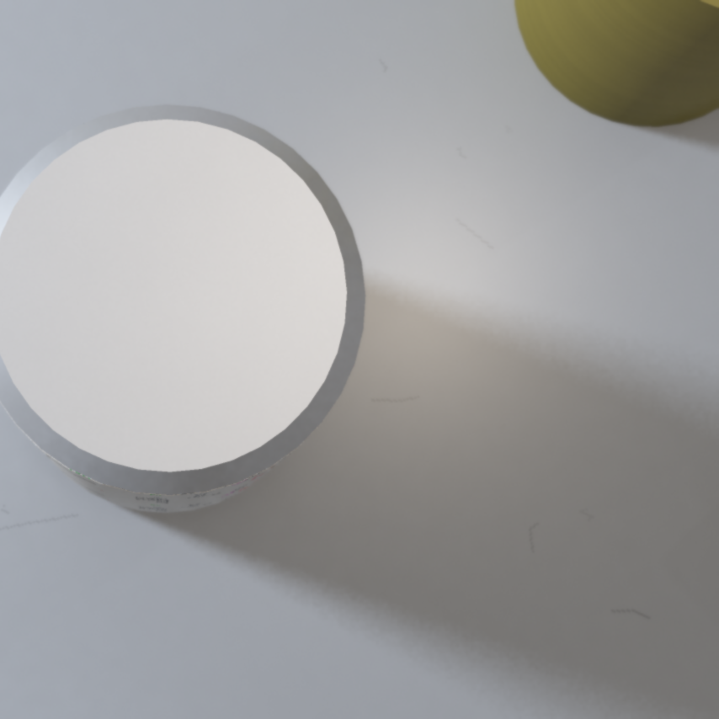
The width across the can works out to 7.3 cm.
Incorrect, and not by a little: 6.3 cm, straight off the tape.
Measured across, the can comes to 6.3 cm.
